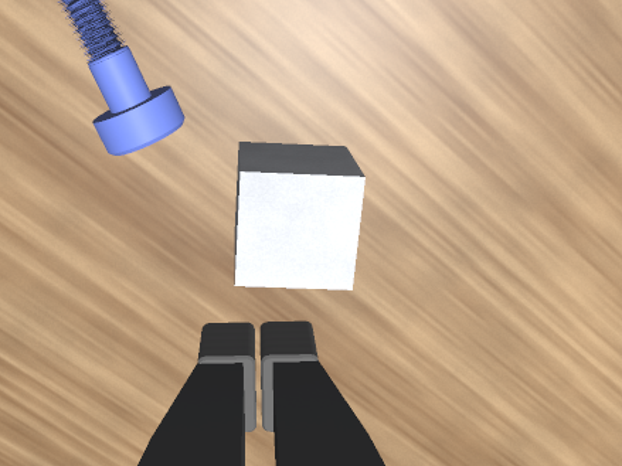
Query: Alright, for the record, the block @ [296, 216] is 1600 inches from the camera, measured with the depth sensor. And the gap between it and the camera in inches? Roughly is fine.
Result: About 9 inches, going by the photo. Is 1600 inches a typo?
